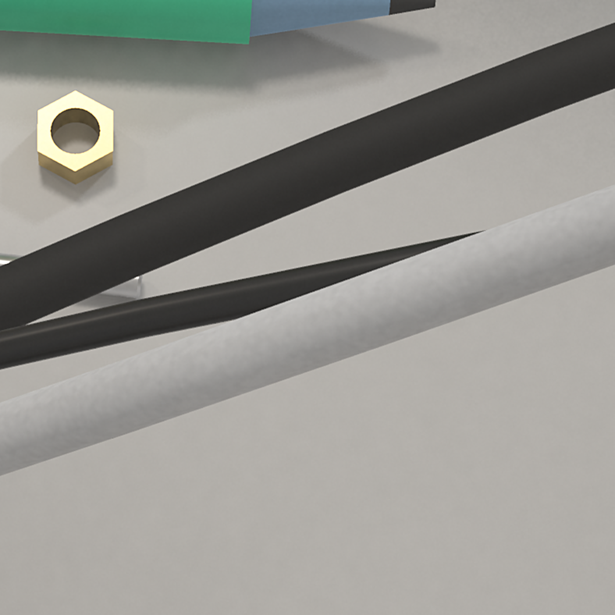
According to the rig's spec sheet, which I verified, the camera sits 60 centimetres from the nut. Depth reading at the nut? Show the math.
Distance ≈ 60.0 cm (from the question)
No estimate is needed, so the answer is 60.0 cm.
